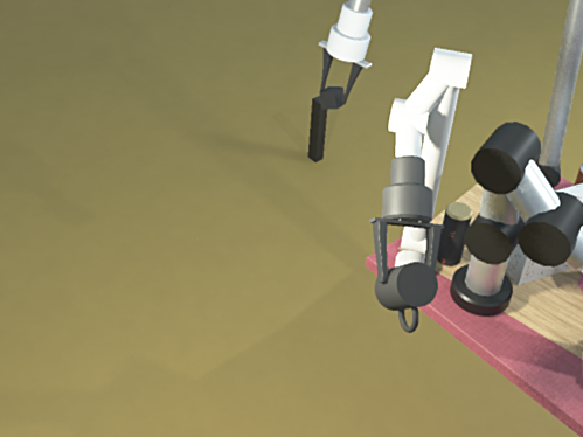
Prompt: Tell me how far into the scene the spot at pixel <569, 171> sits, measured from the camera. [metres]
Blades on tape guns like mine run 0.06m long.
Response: 3.02m.

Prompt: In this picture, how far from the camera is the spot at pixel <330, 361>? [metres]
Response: 2.29m.

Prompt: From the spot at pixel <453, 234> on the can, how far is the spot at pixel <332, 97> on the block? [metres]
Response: 0.4m.

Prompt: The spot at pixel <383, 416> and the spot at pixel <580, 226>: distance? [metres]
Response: 0.97m.

